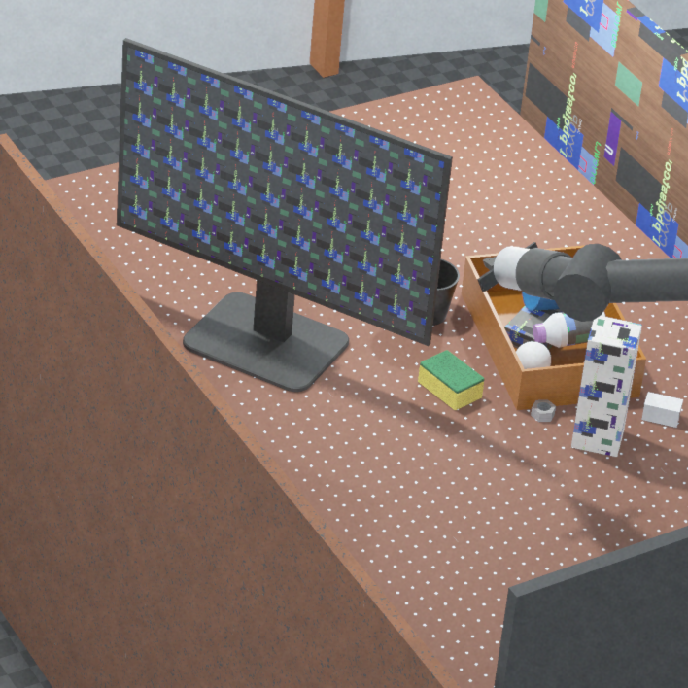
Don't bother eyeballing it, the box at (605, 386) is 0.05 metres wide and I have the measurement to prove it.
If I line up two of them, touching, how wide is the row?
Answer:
That comes to 0.1 metres.
